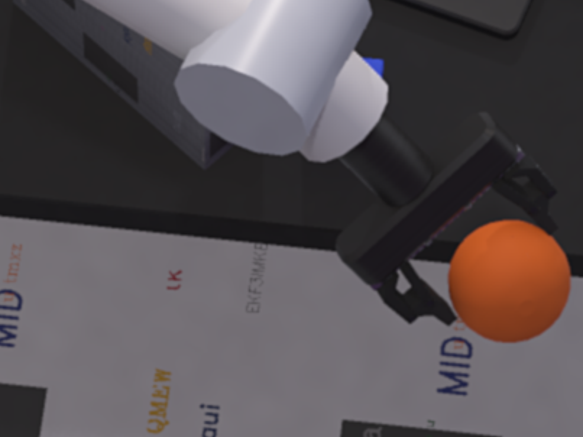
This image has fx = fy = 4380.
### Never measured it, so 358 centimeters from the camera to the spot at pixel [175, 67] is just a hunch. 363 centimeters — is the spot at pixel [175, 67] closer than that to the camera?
yes

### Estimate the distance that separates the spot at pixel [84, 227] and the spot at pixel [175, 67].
91 centimeters

